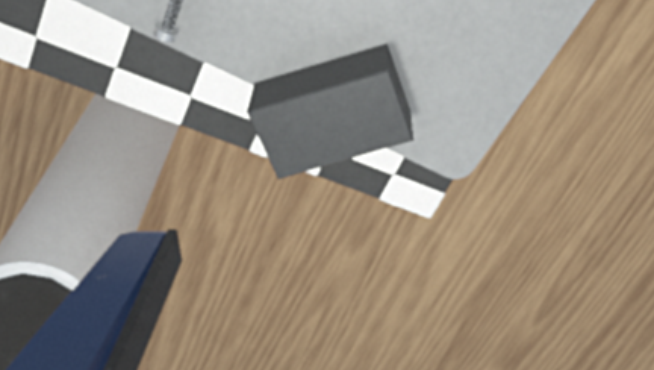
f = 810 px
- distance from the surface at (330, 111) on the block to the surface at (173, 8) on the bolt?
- Estimated: 11.5 cm.
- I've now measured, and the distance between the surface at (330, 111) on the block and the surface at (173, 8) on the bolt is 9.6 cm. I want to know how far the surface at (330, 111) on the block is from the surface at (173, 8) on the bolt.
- It comes to 9.6 cm.
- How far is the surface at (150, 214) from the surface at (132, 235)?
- Straight line: 108.9 cm.
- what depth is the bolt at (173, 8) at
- 42.6 cm from the camera.
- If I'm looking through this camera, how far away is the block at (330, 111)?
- 42.4 cm.
